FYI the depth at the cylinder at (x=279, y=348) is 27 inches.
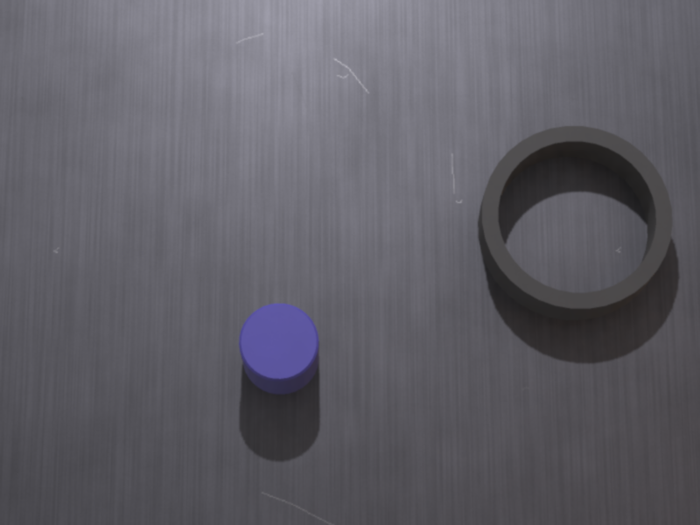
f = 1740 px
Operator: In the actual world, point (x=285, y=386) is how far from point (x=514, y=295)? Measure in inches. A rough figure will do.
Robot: 4 inches.
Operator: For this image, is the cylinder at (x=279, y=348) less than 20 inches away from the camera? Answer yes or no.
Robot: No.
